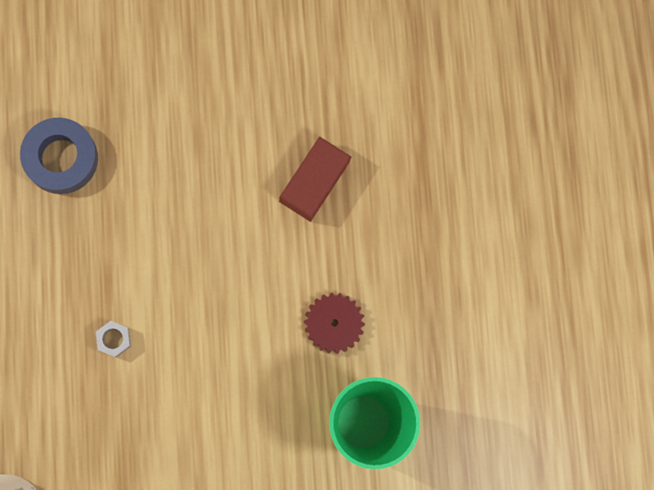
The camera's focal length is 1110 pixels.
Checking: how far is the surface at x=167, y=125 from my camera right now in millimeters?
945 mm
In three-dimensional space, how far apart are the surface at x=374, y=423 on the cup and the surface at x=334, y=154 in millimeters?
225 mm
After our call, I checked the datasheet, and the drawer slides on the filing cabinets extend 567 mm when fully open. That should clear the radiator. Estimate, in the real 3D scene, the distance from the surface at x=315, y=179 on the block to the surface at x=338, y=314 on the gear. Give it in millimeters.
113 mm
